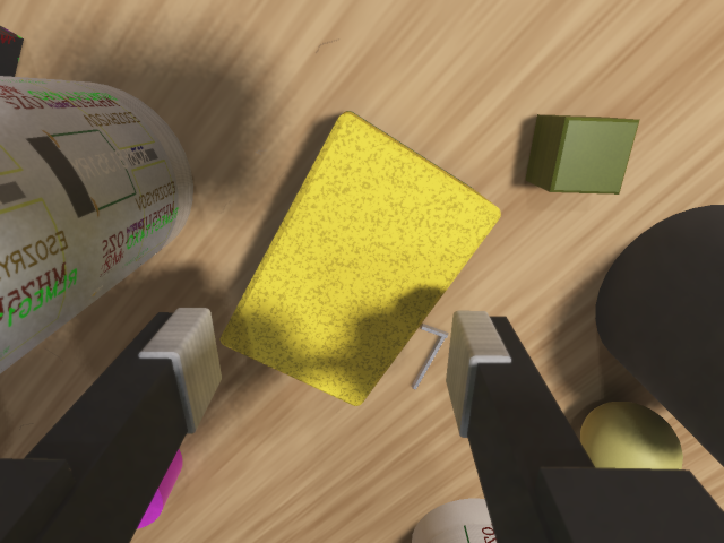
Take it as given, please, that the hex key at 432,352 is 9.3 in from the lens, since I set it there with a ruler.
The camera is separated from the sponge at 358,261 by 6.7 in.
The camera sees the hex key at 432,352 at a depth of 9.3 in.
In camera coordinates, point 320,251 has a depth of 6.6 in.
